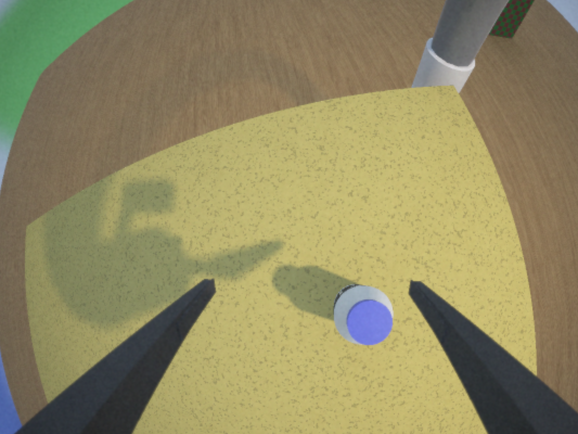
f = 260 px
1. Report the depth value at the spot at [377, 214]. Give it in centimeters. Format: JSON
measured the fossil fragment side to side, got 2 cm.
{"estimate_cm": 28.2}
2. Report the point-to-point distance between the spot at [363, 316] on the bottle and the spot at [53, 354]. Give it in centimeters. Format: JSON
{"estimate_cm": 60.8}
